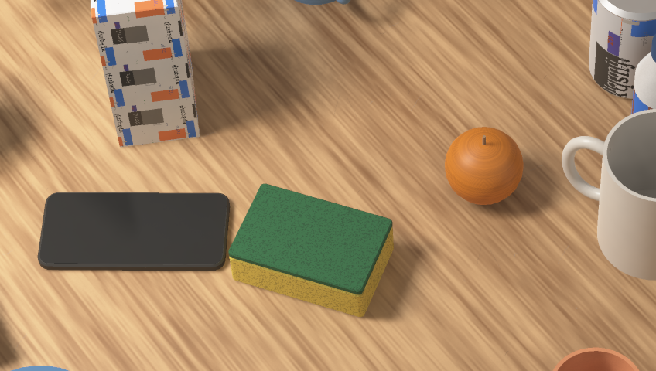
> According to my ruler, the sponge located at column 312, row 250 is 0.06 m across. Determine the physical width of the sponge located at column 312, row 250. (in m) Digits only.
0.06
